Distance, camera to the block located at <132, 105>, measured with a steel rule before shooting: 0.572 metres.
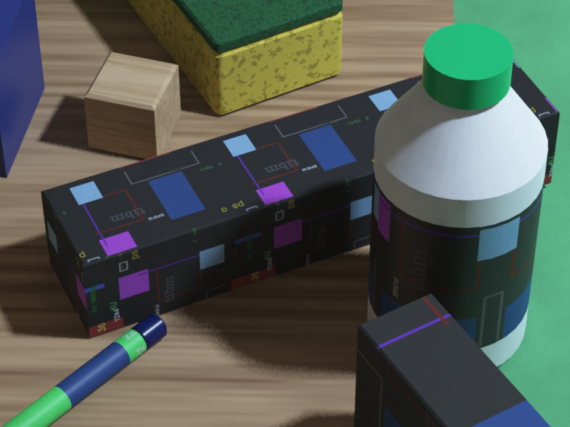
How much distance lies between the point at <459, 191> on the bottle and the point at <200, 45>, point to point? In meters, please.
0.142 metres

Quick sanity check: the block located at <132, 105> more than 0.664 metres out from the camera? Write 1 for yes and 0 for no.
0

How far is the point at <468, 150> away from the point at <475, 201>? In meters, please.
0.013 metres

